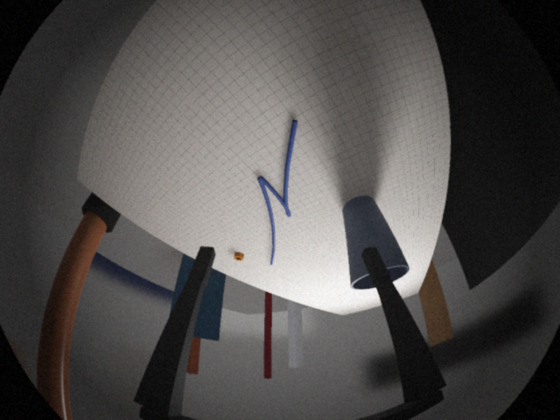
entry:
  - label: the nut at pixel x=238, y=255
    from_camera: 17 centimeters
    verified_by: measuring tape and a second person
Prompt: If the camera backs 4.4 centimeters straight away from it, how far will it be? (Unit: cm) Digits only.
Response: 21.4

